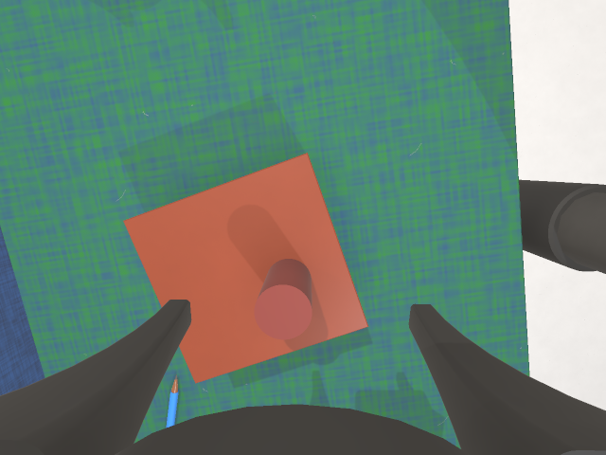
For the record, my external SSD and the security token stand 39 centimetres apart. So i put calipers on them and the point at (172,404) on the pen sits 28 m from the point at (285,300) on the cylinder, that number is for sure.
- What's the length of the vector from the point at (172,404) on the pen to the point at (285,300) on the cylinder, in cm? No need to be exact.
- That 28 m doesn't fit this picture. I'd estimate 28 centimetres.
